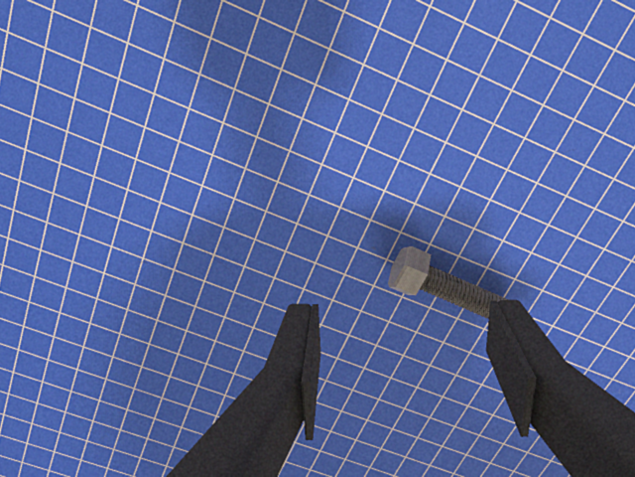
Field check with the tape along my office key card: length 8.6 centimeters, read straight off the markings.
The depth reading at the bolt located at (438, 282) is 15 centimeters.
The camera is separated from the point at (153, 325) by 17 centimeters.
